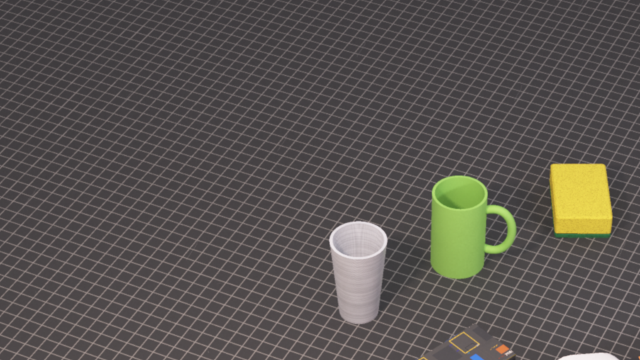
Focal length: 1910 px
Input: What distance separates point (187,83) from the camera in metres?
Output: 2.61
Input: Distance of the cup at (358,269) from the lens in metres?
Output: 2.17
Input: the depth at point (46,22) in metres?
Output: 2.73
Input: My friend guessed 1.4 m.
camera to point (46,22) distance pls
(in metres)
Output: 2.73
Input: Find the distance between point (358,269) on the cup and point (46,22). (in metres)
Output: 0.78
